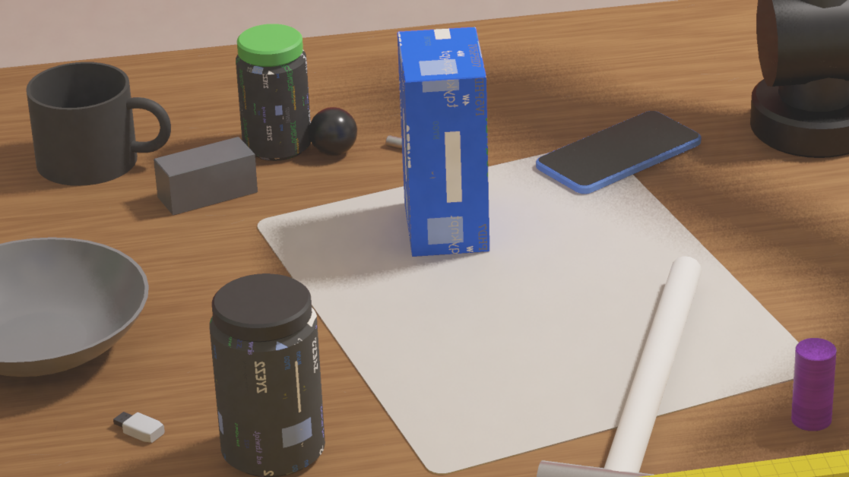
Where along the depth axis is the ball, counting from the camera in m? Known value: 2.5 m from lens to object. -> 2.5 m
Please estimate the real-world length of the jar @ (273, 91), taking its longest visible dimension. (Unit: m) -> roughly 0.14 m
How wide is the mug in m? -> roughly 0.14 m
